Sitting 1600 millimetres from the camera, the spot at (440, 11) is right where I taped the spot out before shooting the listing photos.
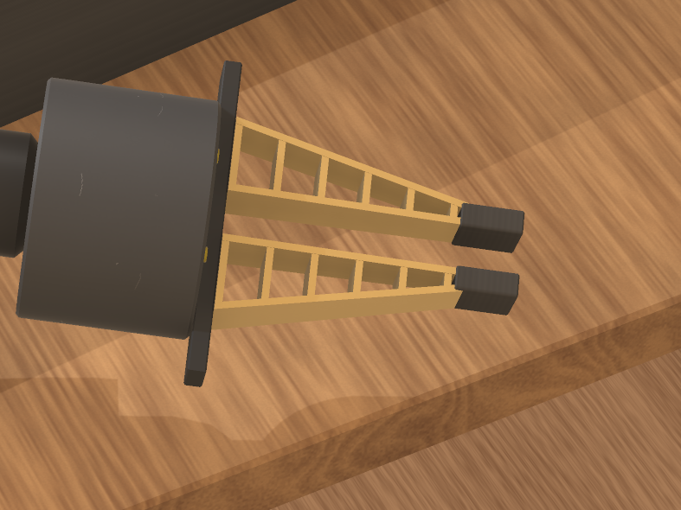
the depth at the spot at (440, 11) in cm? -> 160
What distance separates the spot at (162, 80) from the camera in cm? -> 156.7
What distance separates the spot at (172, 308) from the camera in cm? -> 124.1
